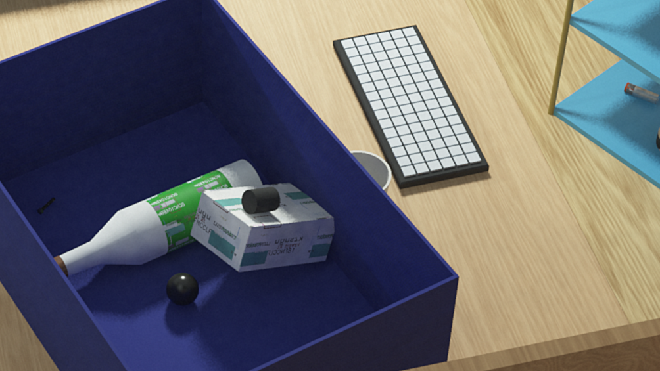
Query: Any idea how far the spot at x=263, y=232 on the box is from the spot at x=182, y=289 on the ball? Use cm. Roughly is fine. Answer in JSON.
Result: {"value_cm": 13}
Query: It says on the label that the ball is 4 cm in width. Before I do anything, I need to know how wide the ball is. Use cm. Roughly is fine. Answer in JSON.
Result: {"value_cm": 4}
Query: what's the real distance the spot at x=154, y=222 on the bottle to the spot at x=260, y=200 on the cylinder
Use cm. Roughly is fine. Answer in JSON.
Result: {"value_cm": 15}
